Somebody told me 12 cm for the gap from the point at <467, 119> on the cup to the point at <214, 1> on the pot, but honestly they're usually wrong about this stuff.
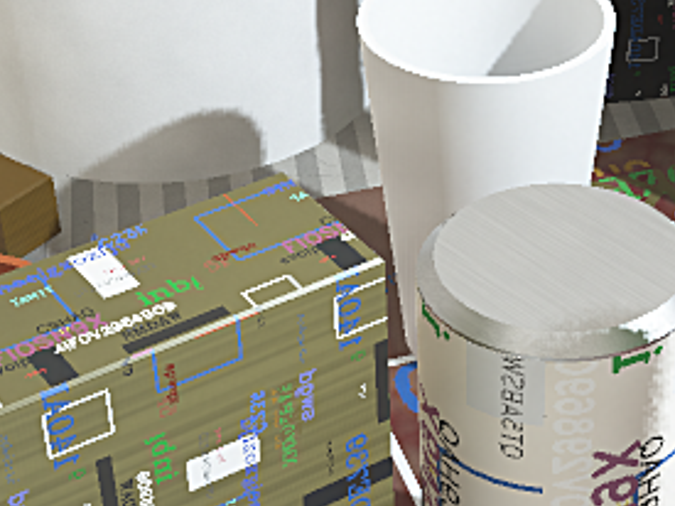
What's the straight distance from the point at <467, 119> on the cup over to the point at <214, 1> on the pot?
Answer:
approx. 15 cm
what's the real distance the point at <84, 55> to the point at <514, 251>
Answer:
approx. 27 cm
